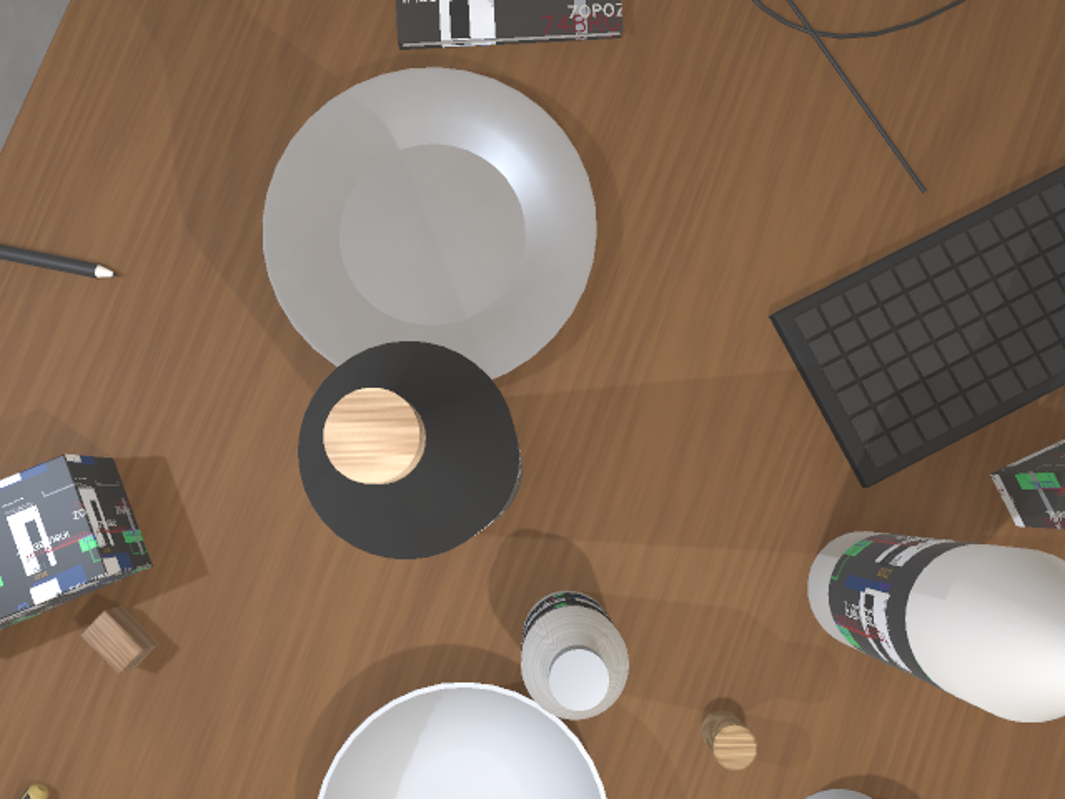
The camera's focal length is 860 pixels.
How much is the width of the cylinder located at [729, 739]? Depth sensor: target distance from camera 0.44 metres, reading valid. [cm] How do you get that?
Distance from the camera ≈ 44.0 cm, as given
Endpoints: (714, 755), (743, 725)
Apparent size = √((743 − 714)² + (755 − 725)²) = 42 px
Real size = distance from the camera × apparent size ÷ focal length = 44.0 × 42 ÷ 860 = 2.1 cm
